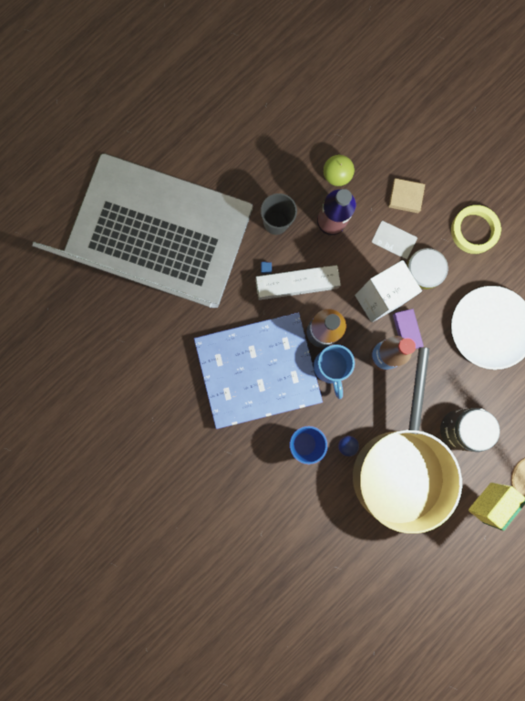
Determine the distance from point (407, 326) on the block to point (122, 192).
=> 2.3 feet
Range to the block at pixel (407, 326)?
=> 5.4 feet
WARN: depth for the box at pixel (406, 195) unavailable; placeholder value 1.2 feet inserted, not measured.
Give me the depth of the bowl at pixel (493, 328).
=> 5.5 feet
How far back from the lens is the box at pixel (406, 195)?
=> 5.5 feet
